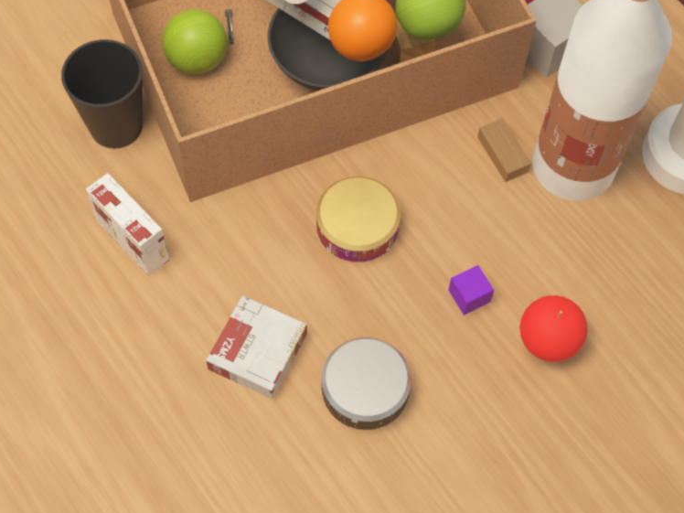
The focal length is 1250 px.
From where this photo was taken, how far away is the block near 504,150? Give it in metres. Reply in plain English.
The camera depth at the block near 504,150 is 1.305 m.
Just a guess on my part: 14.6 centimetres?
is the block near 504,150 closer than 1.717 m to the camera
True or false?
true
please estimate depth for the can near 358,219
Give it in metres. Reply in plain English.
Relative to the camera, the can near 358,219 sits at a depth of 1.249 m.
